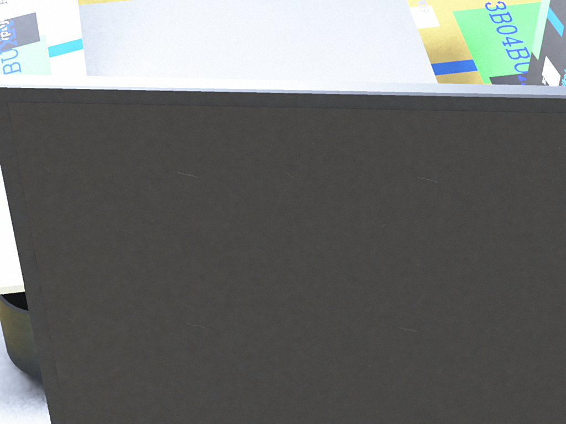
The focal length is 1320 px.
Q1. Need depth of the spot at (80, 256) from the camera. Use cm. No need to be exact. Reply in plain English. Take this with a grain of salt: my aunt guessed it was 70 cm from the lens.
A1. Roughly 64 cm.

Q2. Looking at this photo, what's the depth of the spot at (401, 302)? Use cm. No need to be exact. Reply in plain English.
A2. Roughly 66 cm.

